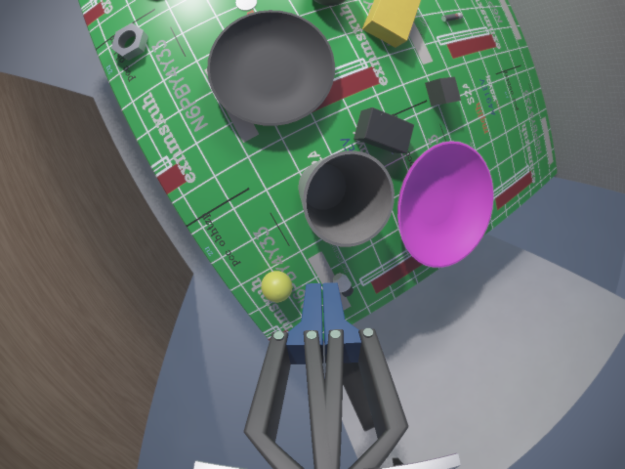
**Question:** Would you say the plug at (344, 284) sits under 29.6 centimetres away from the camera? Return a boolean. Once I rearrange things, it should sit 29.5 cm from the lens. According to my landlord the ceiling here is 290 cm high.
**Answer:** False.

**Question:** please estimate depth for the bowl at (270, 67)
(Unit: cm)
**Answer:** 28.3

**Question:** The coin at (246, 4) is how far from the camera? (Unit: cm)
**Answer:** 25.1

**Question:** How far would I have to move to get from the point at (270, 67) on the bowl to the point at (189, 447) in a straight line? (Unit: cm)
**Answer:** 218.3

